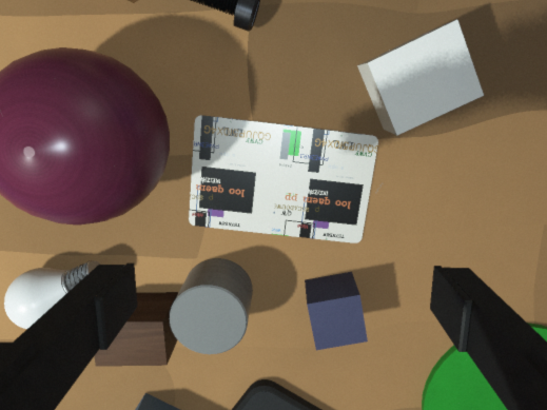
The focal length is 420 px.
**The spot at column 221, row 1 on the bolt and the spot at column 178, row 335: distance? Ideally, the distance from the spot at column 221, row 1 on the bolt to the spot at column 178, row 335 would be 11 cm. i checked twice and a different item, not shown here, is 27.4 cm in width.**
Approx. 14.5 cm

